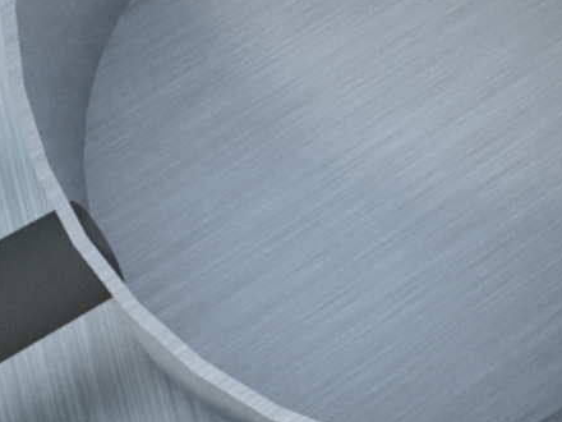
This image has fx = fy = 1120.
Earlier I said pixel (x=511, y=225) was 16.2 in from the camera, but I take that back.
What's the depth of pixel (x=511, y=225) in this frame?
13.6 in
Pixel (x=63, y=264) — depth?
8.7 in
